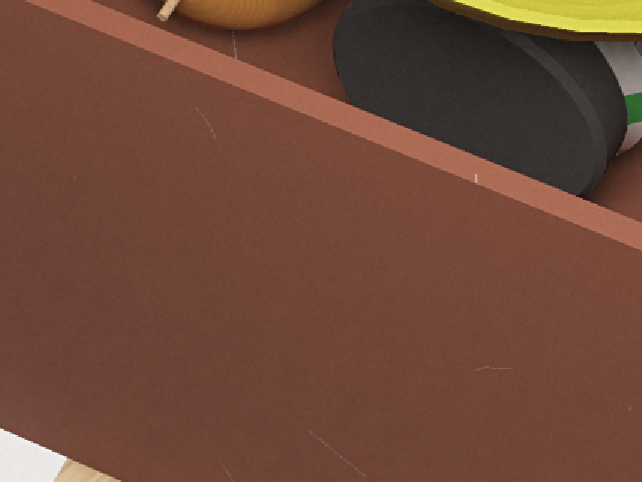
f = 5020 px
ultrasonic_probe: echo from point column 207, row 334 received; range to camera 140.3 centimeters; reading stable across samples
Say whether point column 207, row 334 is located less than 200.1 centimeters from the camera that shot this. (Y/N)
Y
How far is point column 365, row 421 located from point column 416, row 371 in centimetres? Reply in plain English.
3.9 centimeters
